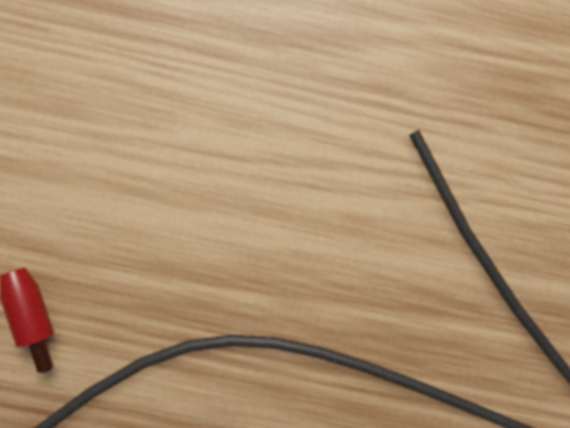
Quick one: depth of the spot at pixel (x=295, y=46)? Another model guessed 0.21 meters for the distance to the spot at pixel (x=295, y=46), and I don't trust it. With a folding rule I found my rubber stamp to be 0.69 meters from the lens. 0.202 meters
